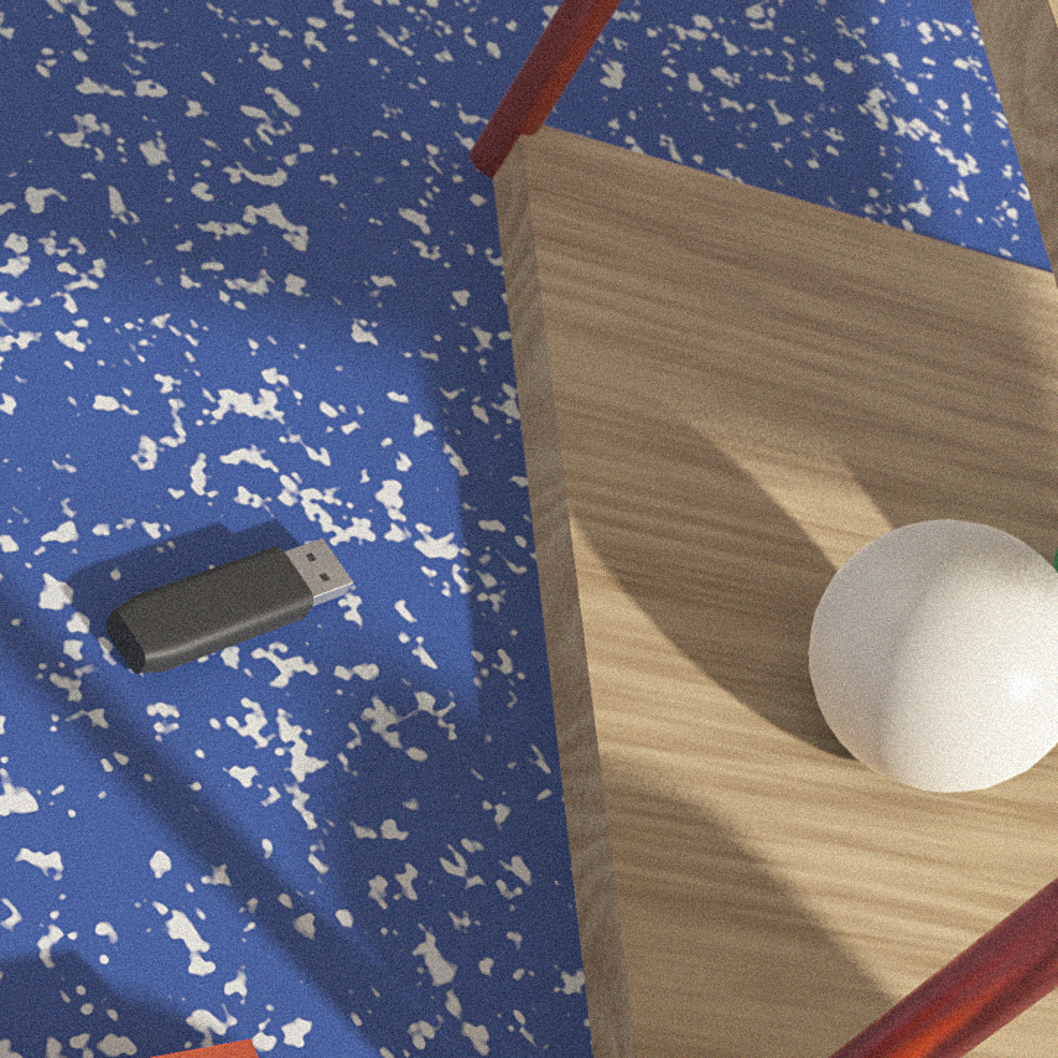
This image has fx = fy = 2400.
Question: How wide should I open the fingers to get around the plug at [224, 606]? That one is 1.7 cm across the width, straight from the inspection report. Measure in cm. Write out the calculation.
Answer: Actual span ≈ 1.7 cm, as given
So the width is 1.7 cm.
